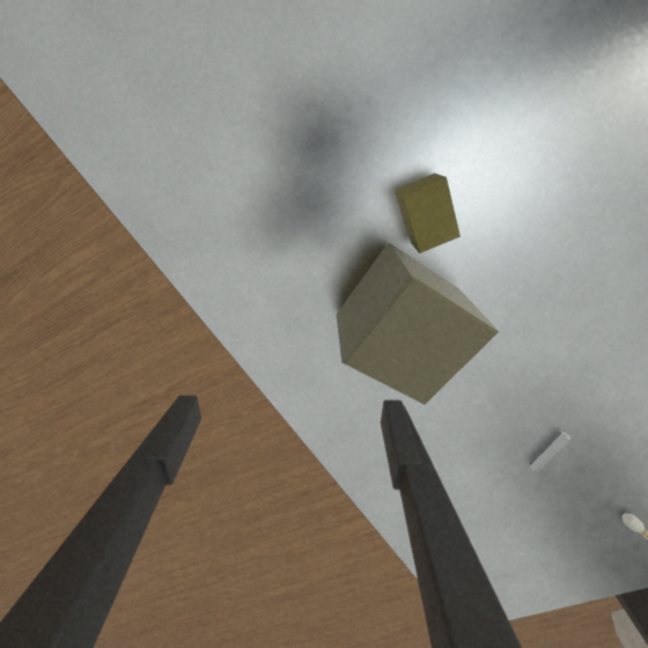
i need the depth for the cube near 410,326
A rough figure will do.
16 cm.
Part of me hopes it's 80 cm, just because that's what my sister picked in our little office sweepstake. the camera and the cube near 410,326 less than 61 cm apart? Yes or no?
Yes.
